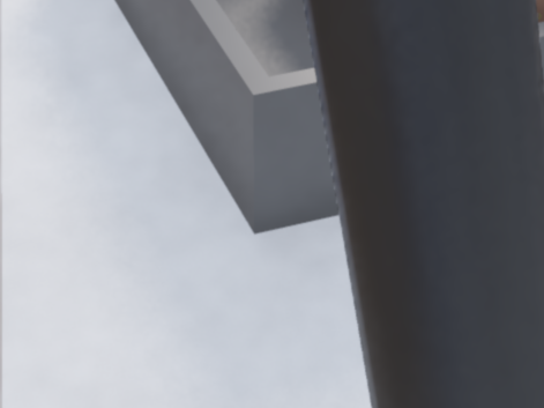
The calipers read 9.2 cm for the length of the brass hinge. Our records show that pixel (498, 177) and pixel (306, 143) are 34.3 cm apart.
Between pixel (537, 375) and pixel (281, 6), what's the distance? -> 48.5 cm
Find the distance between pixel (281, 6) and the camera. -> 81.2 cm from the camera.
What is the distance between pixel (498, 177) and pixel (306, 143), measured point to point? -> I get 34.3 cm.
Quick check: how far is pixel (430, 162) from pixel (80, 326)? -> It comes to 33.6 cm.
